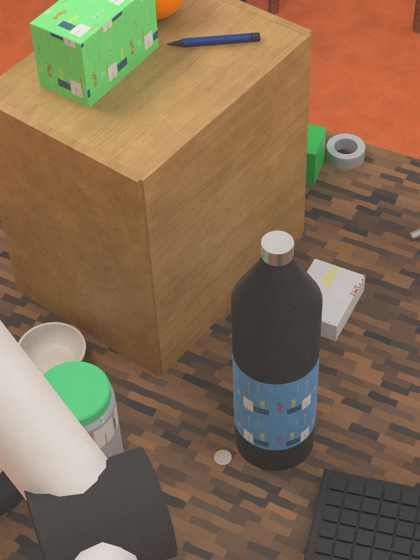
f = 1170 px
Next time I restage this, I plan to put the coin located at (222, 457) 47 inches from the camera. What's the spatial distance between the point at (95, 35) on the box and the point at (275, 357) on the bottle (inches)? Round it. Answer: 14 inches.
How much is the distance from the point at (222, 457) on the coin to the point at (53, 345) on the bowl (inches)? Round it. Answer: 10 inches.
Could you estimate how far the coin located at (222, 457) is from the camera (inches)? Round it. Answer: 50 inches.
